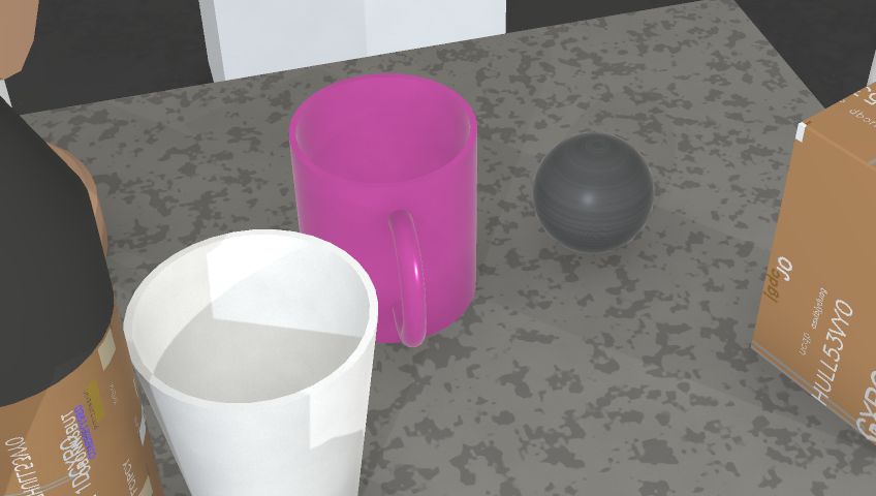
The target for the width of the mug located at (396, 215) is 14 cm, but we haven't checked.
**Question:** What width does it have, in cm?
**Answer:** 7.8

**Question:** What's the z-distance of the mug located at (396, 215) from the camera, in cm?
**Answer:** 53.8

